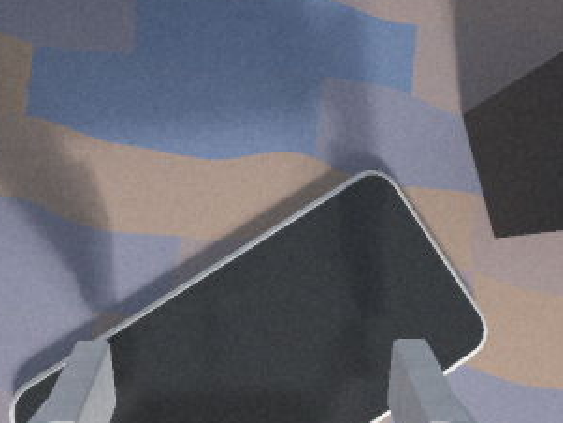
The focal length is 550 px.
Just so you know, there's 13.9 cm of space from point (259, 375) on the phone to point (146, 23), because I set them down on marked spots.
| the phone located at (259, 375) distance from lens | 19.1 cm |
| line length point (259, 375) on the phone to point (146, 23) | 13.9 cm |
